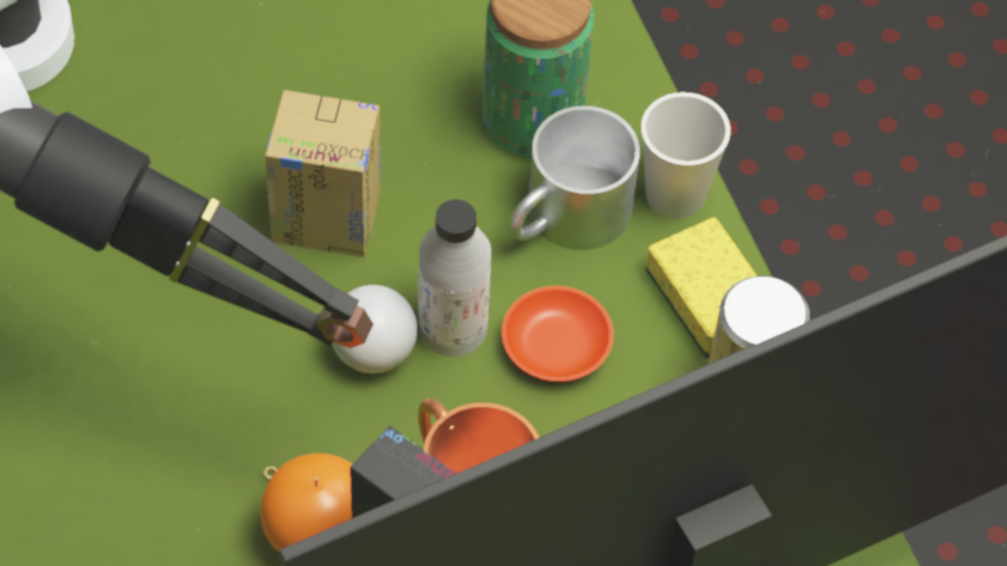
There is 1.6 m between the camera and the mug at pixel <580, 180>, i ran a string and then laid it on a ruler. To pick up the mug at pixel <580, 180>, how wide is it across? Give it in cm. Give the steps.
Distance from the camera ≈ 160.0 cm (as stated)
Edges: (531, 169), (635, 186)
Span in pixels = √((635 − 531)² + (186 − 169)²) = 105 px
Focal length ≈ 2670 px
True span = distance from the camera × span in pixels ÷ focal length = 160.0 × 105 ÷ 2670 = 6.3 cm
